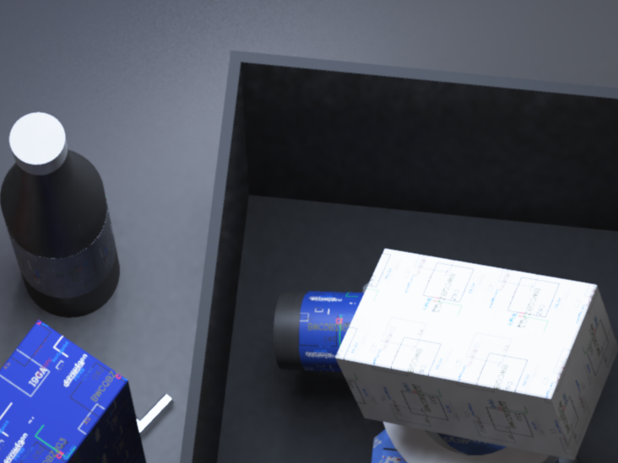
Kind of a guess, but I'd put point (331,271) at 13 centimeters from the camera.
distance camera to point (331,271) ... 174 centimeters
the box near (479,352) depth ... 149 centimeters
